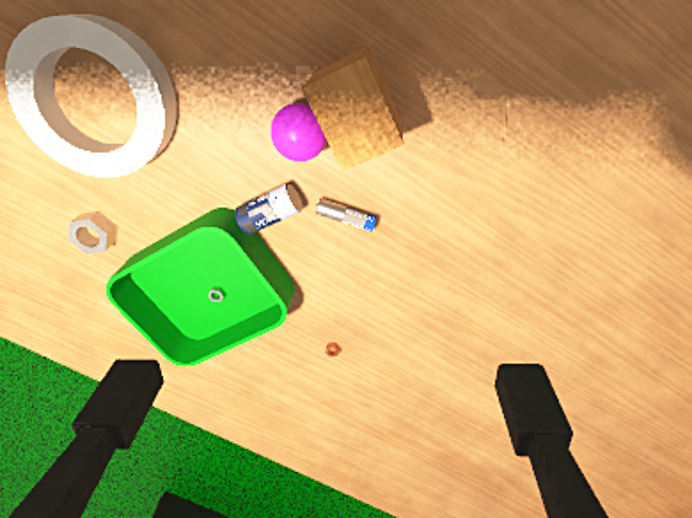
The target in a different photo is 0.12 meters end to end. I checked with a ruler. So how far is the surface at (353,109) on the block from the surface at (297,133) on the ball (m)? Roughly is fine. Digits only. 0.05
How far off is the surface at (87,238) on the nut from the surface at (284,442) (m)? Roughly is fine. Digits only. 0.31
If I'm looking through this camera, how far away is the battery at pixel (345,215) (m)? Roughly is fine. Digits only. 0.39
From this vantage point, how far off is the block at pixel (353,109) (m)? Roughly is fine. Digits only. 0.3
